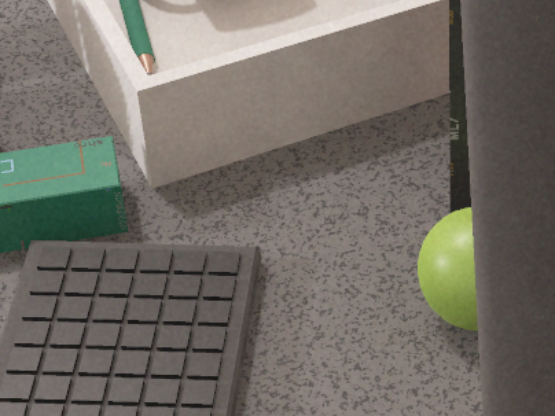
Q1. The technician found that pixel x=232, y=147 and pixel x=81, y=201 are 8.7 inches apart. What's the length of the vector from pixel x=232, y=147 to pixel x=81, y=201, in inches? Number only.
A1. 8.7

